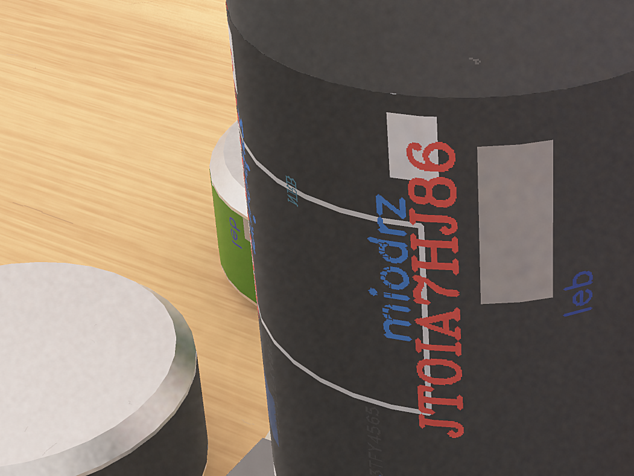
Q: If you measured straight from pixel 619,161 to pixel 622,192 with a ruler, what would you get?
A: 0.2 inches
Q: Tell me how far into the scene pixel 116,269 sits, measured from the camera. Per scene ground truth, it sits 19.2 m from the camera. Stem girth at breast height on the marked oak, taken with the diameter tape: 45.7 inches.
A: It looks closer to 19.2 inches, so I'd double-check that 19.2 m.
